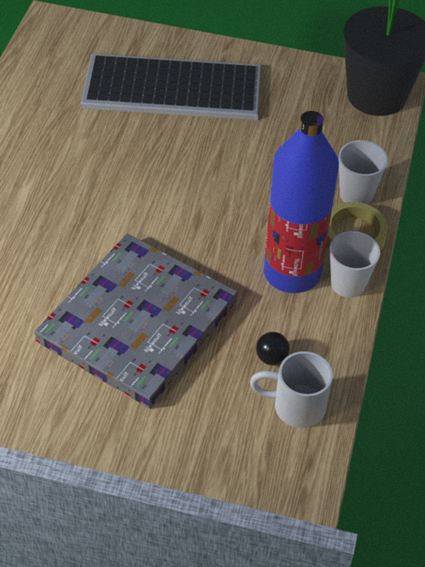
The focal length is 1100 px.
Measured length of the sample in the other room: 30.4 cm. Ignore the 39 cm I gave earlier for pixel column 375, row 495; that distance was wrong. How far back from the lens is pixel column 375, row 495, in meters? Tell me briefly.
The camera depth at pixel column 375, row 495 is 2.18 meters.

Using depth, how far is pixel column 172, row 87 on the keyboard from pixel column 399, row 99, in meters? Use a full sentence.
The straight-line distance between pixel column 172, row 87 on the keyboard and pixel column 399, row 99 is 0.39 meters.

